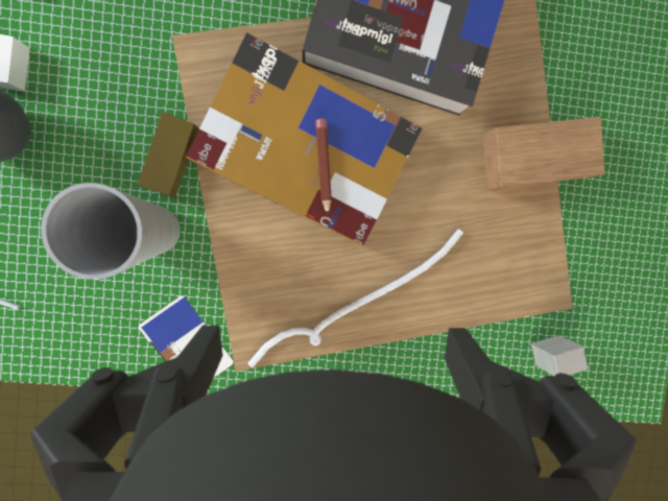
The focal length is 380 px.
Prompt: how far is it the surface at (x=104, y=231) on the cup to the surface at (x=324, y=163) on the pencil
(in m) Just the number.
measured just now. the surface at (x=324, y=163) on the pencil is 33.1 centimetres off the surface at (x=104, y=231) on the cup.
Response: 0.331

